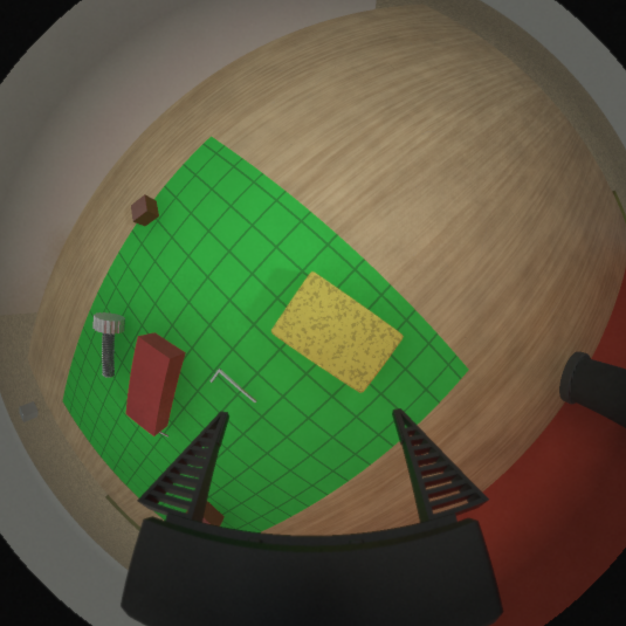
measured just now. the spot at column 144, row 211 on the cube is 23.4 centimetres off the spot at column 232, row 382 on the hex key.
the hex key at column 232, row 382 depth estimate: 25.6 centimetres
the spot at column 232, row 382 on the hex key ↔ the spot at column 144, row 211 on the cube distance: 23.4 centimetres
